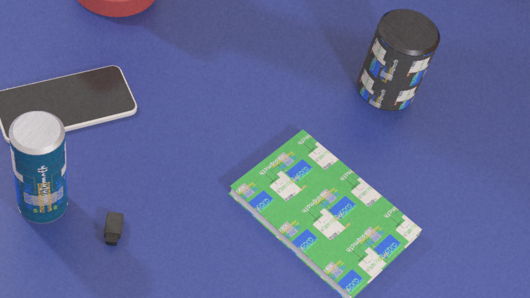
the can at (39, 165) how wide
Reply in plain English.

The width of the can at (39, 165) is 51mm.

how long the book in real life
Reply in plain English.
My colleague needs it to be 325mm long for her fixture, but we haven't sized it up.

Along its longest axis, the book measures 182mm.

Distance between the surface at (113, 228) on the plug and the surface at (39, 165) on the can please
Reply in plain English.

The segment joining the surface at (113, 228) on the plug and the surface at (39, 165) on the can has a length of 123mm.

